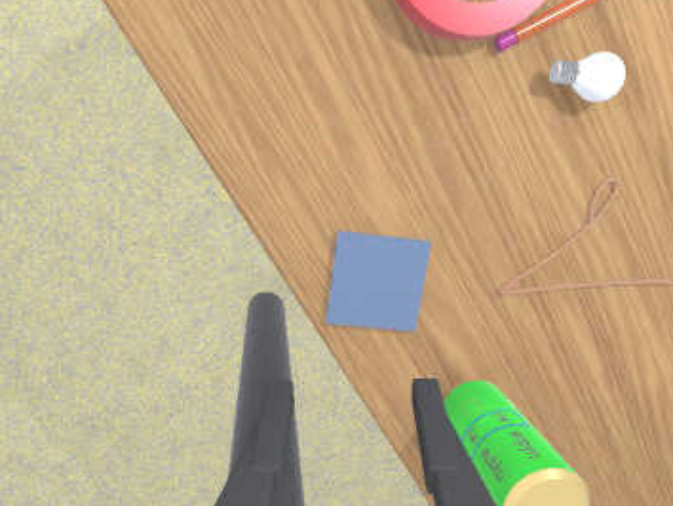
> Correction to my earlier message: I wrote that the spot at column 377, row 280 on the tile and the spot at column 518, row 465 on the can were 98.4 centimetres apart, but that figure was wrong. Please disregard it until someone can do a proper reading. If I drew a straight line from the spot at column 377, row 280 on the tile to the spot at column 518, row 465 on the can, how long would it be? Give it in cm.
15.5
